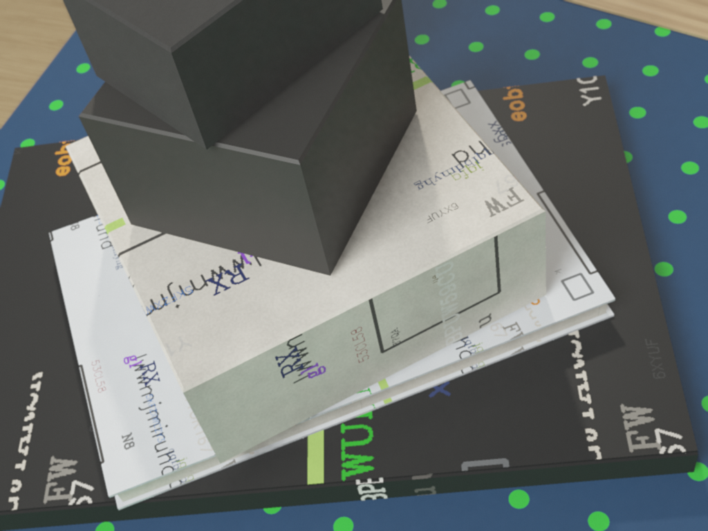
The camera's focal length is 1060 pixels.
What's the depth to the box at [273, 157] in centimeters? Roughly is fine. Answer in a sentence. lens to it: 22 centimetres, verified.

The box at [273, 157] has a depth from the camera of 22 centimetres.

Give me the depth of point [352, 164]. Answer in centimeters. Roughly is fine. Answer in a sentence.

Along the camera's viewing axis, point [352, 164] is 24 centimetres out.

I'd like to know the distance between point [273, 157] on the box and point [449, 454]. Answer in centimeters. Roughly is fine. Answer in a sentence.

A straight line from point [273, 157] on the box to point [449, 454] would be 9 centimetres long.

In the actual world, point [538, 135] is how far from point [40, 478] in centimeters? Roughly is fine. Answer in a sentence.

The distance from point [538, 135] to point [40, 478] is 17 centimetres.

